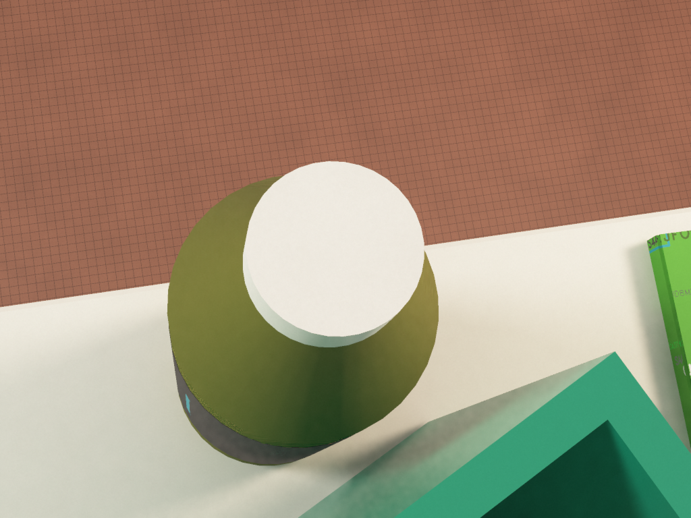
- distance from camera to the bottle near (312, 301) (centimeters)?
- 18.8 cm
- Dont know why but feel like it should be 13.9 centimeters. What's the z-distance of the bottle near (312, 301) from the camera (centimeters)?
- 18.8 cm
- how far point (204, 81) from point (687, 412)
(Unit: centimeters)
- 83.3 cm
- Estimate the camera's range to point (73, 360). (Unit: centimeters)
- 36 cm
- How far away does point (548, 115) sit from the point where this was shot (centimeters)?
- 117.8 cm
